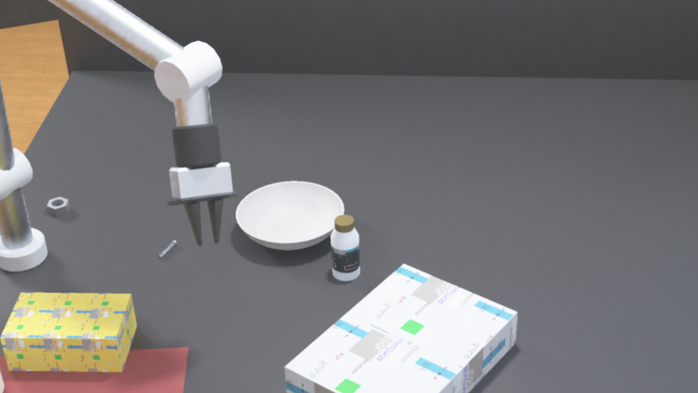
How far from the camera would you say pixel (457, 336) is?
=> 1.61 metres
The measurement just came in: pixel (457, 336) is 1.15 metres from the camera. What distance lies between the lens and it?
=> 1.15 metres
